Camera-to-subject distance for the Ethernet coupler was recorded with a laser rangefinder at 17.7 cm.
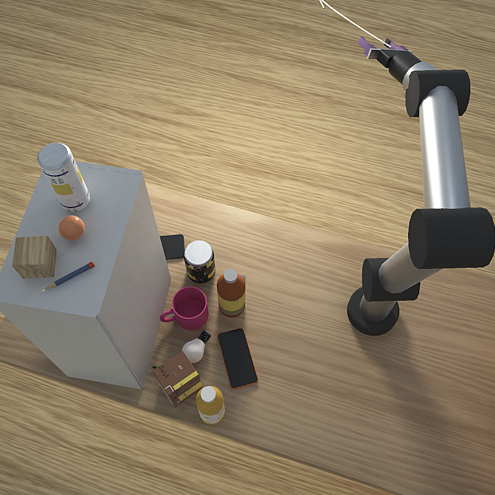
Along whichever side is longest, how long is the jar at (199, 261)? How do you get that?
Distance from the camera ≈ 138.2 cm
Opposite edges: (197, 240), (201, 283)
Span in pixels = √((201 - 197)² + (283 - 240)²) = 43 px
Focal length ≈ 560 px
Physical span = distance from the camera · span in pixels / focal length = 138.2 · 43 / 560 = 10.6 cm
